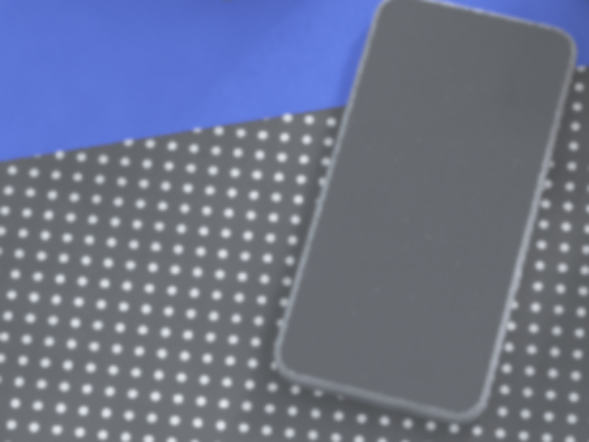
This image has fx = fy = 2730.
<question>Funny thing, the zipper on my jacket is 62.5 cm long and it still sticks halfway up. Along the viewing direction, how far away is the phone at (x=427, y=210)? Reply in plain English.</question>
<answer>The depth of the phone at (x=427, y=210) is 97.7 cm.</answer>
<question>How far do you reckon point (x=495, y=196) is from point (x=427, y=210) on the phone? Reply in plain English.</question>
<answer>Taking depth into account, point (x=427, y=210) on the phone and point (x=495, y=196) are 2.5 cm apart.</answer>
